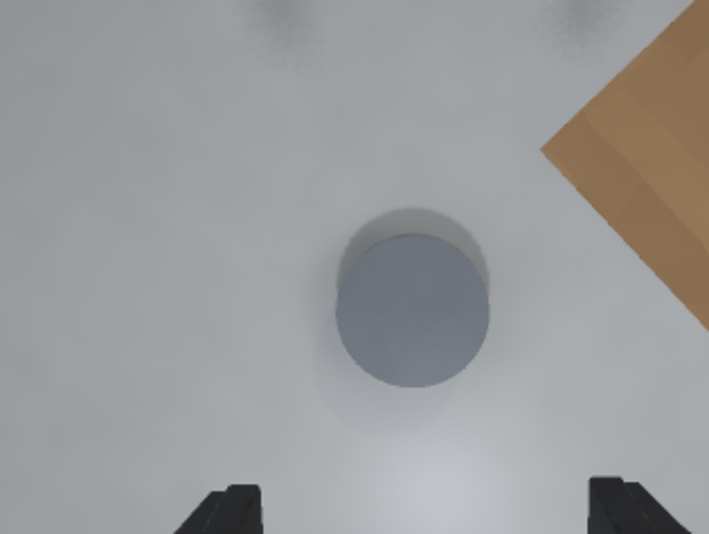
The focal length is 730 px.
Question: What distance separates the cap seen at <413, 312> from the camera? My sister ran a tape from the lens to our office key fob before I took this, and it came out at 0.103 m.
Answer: That's 0.27 m.

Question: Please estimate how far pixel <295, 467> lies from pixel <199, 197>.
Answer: Approximately 0.115 m.

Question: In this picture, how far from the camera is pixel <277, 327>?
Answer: That's 0.292 m.

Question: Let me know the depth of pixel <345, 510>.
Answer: It's 0.299 m away.

